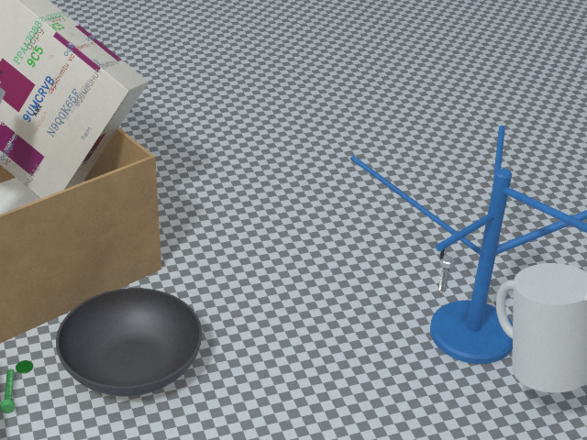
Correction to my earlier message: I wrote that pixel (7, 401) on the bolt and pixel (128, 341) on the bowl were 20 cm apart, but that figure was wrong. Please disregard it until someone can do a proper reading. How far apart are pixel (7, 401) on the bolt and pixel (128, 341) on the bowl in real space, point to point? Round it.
About 16 cm
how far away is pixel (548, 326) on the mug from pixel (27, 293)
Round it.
About 57 cm
